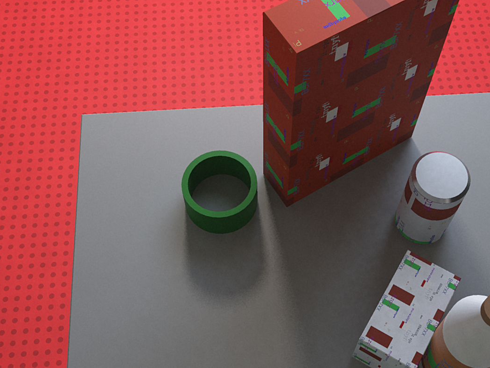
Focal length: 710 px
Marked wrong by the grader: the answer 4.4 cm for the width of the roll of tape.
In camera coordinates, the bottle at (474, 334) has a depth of 65.6 cm.
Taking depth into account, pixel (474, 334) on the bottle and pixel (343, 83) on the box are 27.3 cm apart.
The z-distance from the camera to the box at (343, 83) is 72 cm.
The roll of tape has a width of 9 cm.
